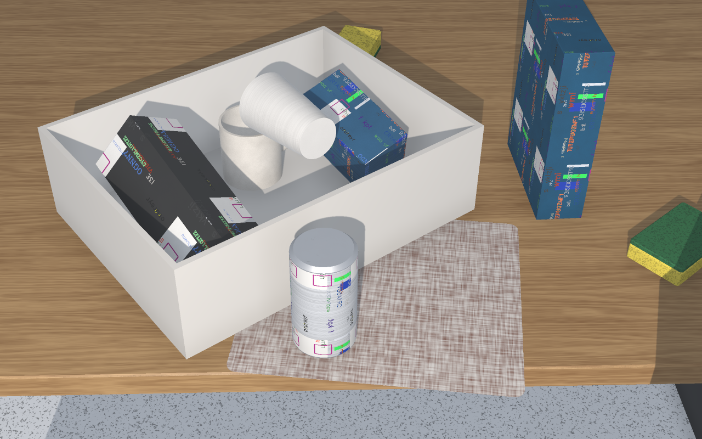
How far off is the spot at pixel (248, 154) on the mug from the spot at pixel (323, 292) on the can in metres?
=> 0.296 meters
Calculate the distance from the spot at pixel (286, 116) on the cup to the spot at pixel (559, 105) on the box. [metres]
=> 0.298 meters
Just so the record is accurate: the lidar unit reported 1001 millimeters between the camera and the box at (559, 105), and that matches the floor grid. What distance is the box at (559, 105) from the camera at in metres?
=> 1.001 meters
